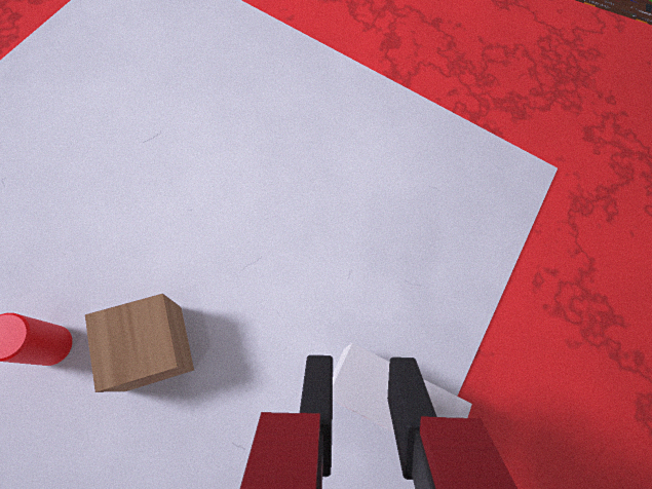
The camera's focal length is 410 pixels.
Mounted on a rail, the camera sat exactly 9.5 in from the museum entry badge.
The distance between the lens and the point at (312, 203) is 9.4 in.
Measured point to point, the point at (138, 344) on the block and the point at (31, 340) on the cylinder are 1.7 in apart.
